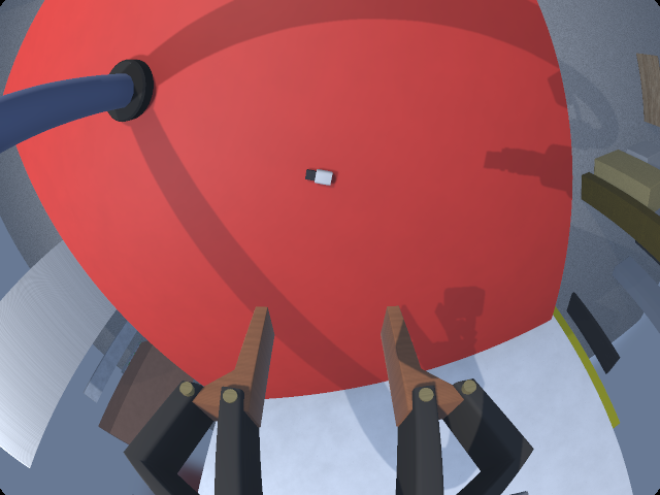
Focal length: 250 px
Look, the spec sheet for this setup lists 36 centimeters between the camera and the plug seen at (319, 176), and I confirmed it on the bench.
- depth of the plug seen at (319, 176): 36 centimeters
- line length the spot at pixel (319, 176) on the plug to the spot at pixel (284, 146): 6.9 centimeters
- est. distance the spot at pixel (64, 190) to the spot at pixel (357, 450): 103.5 centimeters
